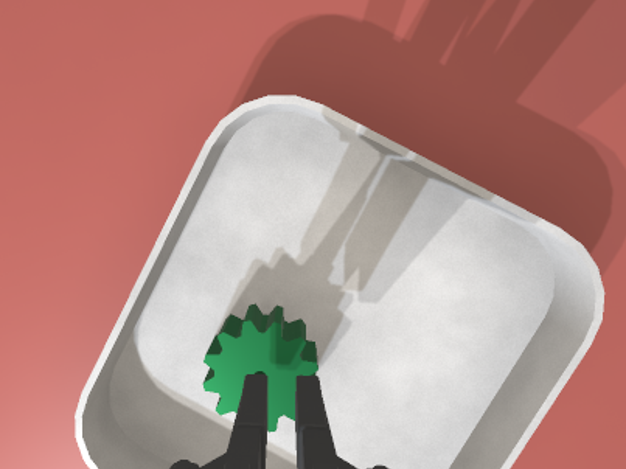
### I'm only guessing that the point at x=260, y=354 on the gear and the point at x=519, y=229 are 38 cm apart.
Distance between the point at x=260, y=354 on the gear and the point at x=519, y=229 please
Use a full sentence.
The segment joining the point at x=260, y=354 on the gear and the point at x=519, y=229 has a length of 13 cm.

